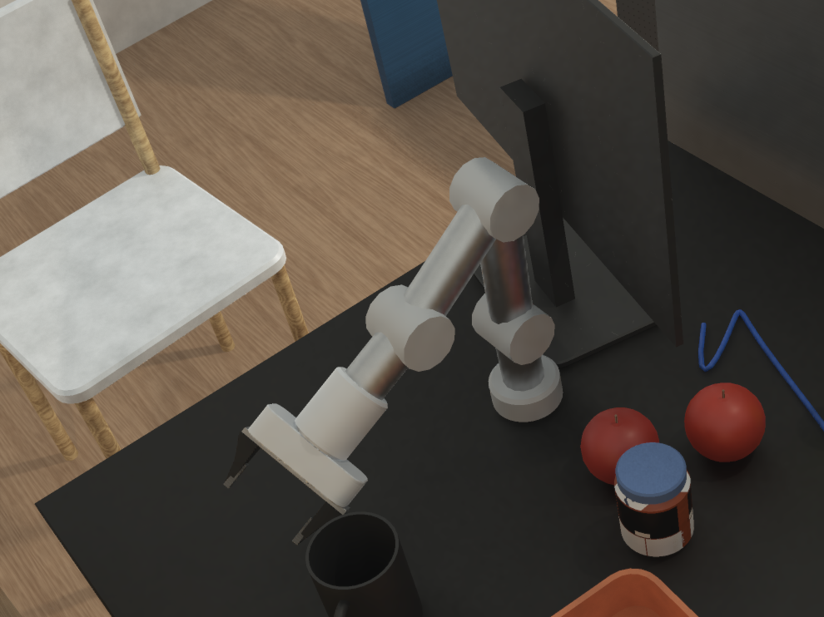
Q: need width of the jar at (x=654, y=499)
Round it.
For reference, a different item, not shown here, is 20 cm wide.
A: 7 cm
